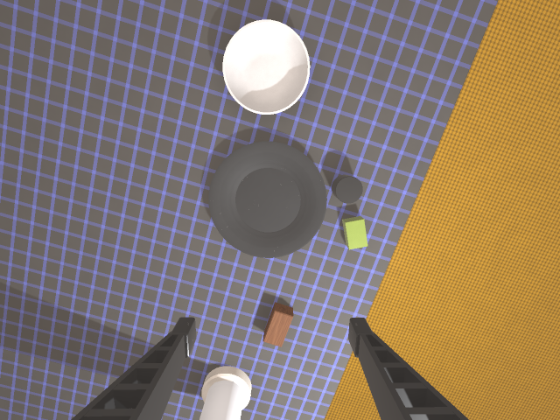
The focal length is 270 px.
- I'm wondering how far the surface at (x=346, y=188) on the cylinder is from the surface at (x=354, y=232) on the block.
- 7.4 cm.
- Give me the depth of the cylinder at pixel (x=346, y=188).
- 39.7 cm.
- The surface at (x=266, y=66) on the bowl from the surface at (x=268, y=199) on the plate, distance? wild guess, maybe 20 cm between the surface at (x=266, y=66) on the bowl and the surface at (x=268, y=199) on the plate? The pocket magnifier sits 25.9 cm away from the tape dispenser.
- 19.6 cm.
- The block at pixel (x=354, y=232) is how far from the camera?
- 42.2 cm.
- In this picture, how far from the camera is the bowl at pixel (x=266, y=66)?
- 38.9 cm.
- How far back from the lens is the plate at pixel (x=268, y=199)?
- 43 cm.
